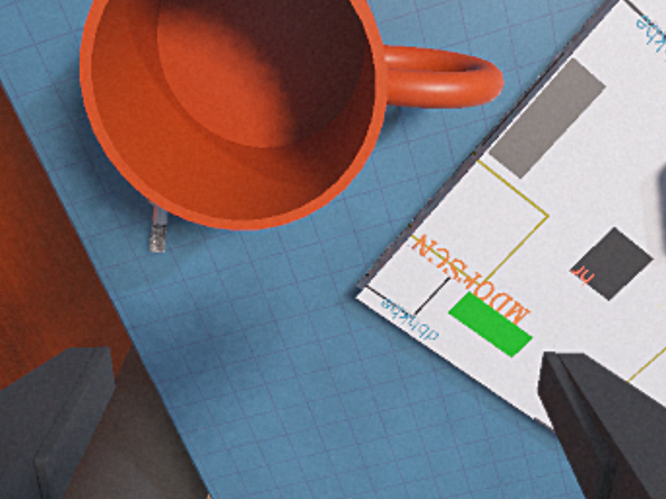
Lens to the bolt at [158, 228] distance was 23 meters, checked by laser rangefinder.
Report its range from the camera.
That 23 meters doesn't fit this picture. I'd estimate 0.268 meters.
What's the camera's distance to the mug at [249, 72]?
About 0.248 meters.
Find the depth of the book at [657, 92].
About 0.242 meters.
